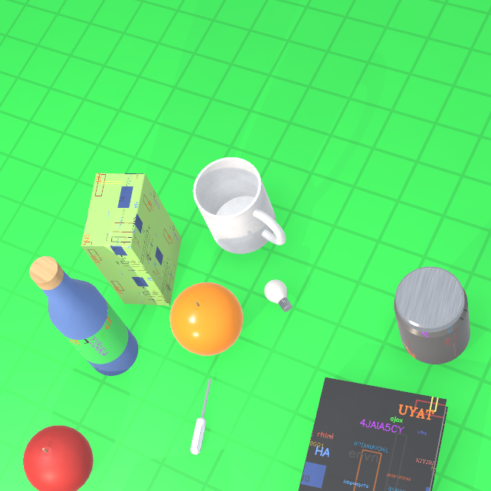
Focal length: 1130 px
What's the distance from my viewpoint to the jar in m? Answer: That's 1.135 meters.
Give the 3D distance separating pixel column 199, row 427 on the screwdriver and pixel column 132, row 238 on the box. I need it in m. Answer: About 0.225 meters apart.
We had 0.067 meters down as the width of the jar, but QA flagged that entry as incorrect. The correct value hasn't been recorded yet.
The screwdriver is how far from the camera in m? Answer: Looks like 1.246 meters.
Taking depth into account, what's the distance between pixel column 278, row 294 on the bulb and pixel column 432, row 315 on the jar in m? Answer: Somewhere around 0.204 meters.
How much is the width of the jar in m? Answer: Around 0.071 meters, I'd say.
